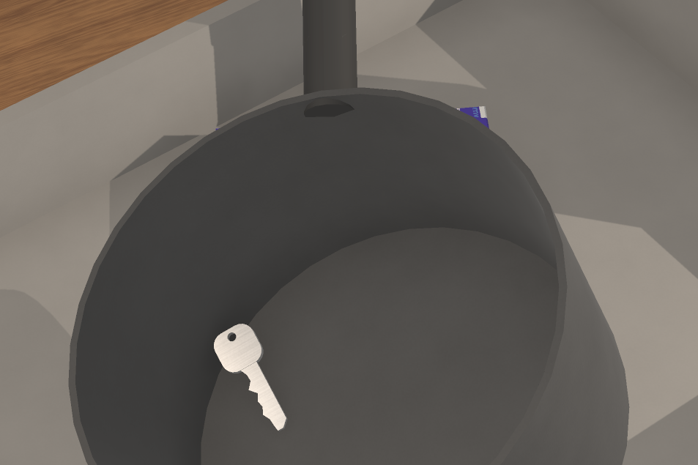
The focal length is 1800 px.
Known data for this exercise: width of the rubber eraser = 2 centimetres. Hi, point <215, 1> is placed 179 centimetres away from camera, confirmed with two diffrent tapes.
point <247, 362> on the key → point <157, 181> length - 9 centimetres
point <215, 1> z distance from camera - 179 centimetres
